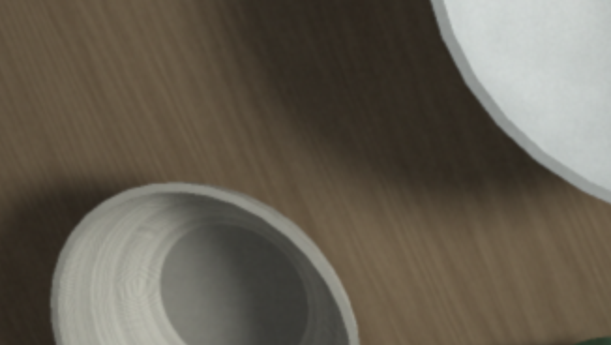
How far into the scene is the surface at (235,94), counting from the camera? 10.3 inches.
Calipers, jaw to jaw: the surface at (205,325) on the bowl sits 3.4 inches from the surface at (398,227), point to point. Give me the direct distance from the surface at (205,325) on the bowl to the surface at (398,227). 3.4 inches.
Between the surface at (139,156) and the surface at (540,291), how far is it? 5.9 inches.
